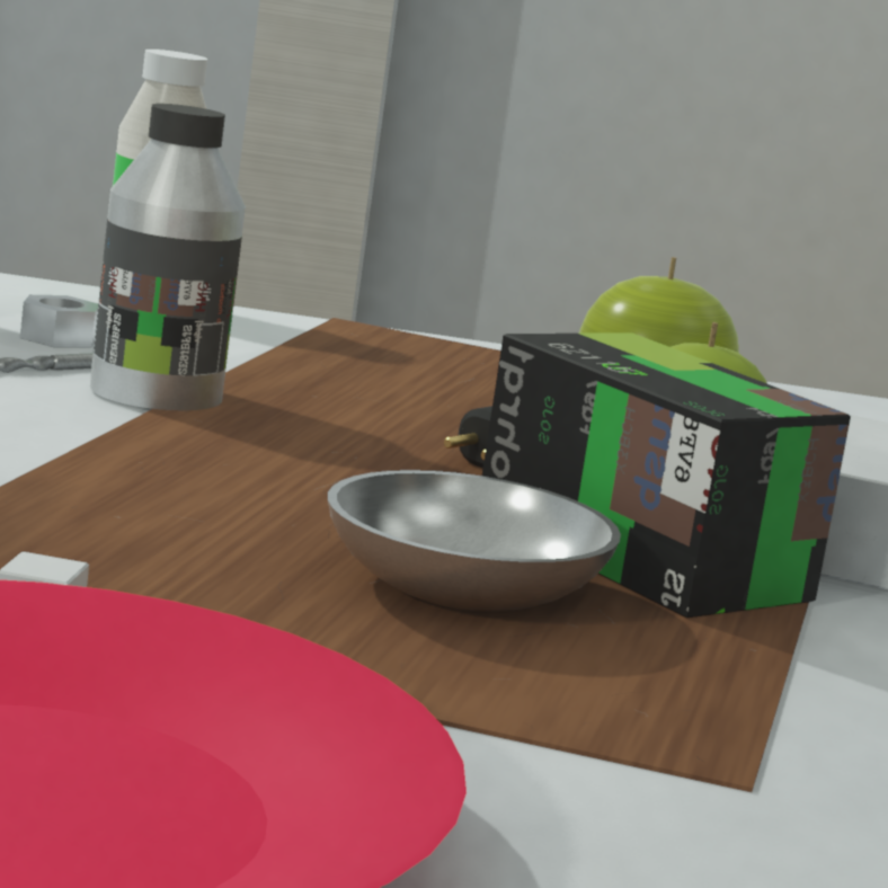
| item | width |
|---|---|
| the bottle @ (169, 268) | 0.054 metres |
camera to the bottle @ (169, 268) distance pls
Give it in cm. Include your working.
Real span ≈ 5.4 cm, as given
Edges: (103, 249), (238, 264)
Span in the image = √((238 - 103)² + (264 - 249)²) = 136 px
Focal length ≈ 2150 px
Distance from the camera = focal length × real span / span in the image = 2150 × 5.4 / 136 = 85.4 cm
